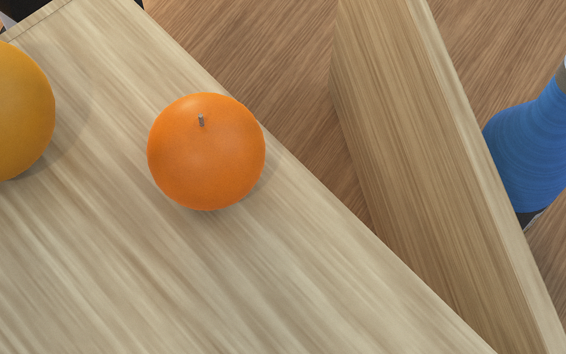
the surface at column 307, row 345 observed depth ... 40 centimetres
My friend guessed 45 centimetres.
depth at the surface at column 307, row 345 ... 40 centimetres
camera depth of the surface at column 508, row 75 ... 82 centimetres
